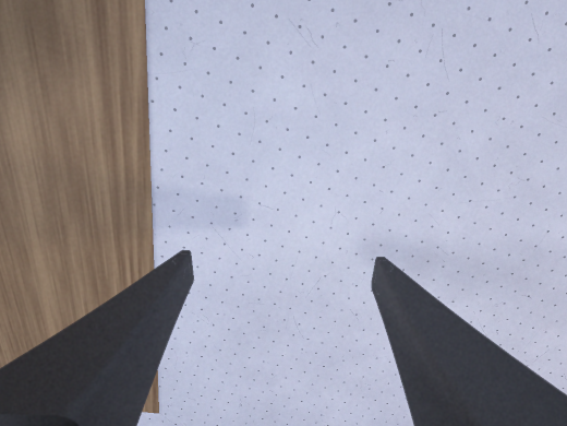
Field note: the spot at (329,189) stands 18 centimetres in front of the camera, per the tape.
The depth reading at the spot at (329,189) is 18 centimetres.
